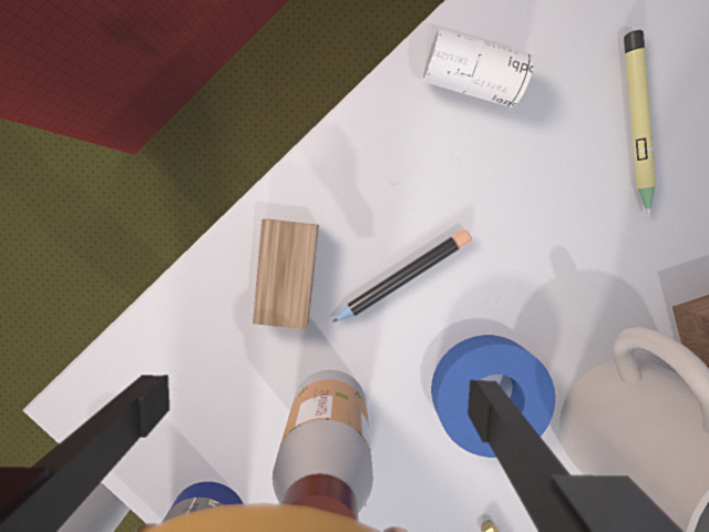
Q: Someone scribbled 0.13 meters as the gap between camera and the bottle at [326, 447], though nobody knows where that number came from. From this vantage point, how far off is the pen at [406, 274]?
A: ~0.239 meters
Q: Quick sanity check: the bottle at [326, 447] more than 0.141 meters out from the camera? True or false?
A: true
